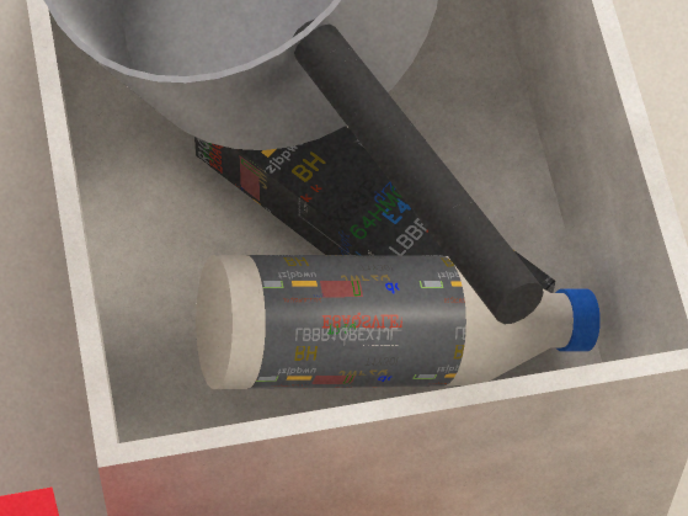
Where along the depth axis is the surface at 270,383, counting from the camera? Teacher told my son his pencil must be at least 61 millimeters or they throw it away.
approximately 995 millimeters

